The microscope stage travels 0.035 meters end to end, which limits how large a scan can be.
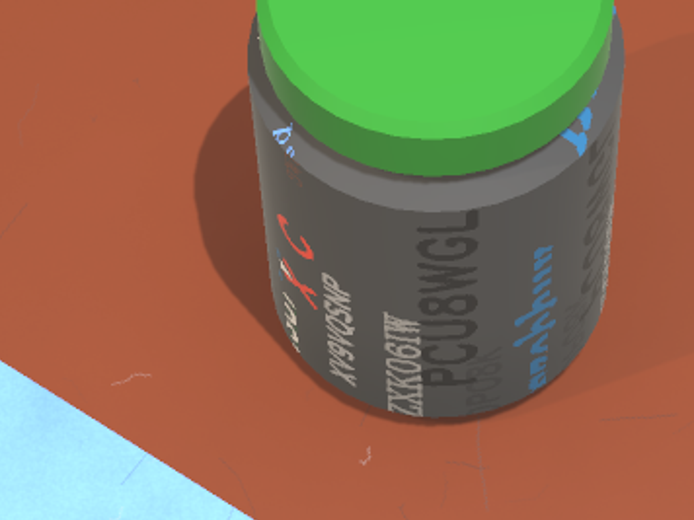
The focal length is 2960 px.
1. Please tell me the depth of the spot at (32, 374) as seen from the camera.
about 0.567 meters
